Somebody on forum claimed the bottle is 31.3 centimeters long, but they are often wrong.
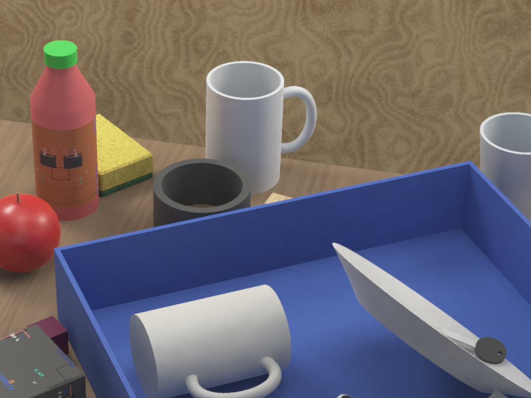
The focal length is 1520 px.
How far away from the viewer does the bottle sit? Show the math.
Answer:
Real size ≈ 17.6 cm
Endpoints: (60, 40), (67, 220)
Apparent size = √((67 - 60)² + (220 - 40)²) = 180 px
Distance from the camera = focal length · real size / apparent size = 1520 · 17.6 / 180 = 148.6 cm
